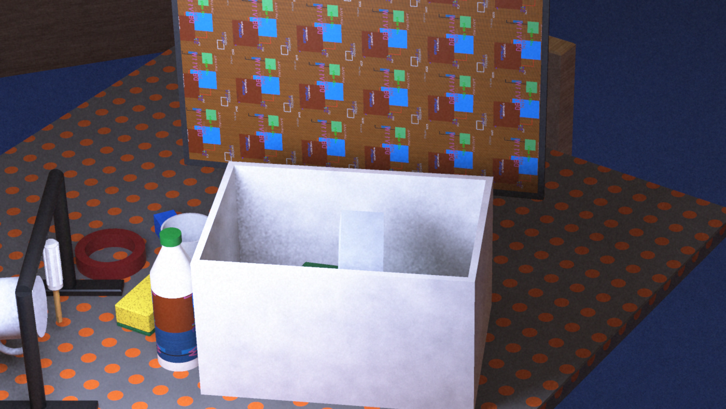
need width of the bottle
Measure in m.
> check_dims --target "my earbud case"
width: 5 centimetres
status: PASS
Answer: 0.06 m.
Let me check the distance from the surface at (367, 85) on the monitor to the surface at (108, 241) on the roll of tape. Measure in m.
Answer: 0.5 m.
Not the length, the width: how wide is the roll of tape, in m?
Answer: 0.11 m.
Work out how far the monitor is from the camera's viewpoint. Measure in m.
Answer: 3.07 m.
